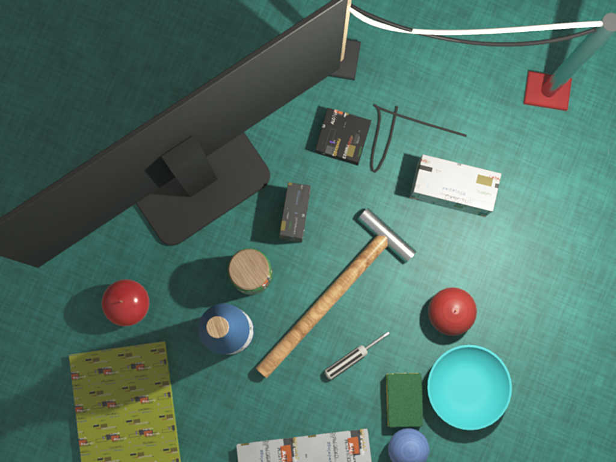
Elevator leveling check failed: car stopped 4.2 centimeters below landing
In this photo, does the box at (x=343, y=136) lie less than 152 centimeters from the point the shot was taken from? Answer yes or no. No.
